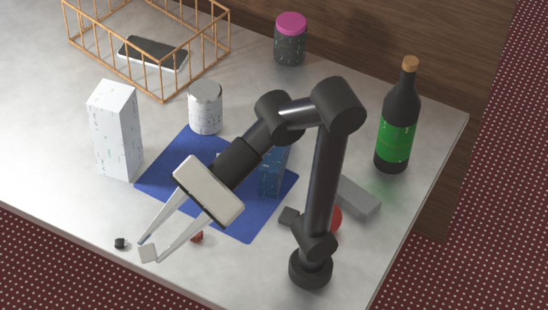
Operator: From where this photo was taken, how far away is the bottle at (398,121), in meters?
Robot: 1.8 m
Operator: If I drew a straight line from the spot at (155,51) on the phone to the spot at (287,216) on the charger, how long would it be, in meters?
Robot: 0.6 m
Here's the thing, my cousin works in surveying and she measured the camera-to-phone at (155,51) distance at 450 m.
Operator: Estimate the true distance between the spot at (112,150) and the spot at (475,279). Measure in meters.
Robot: 1.2 m
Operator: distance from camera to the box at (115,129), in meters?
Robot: 1.8 m
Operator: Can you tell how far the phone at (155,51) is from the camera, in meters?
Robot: That 450 m doesn't fit this picture. I'd estimate 2.2 m.
